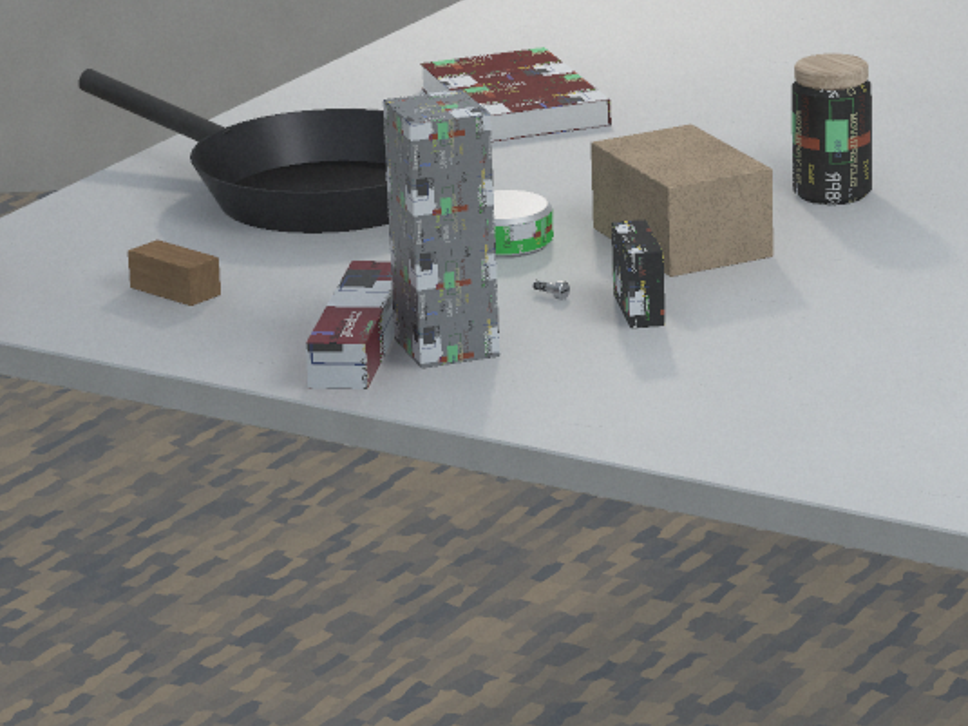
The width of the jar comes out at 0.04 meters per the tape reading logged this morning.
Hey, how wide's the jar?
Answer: 0.04 meters
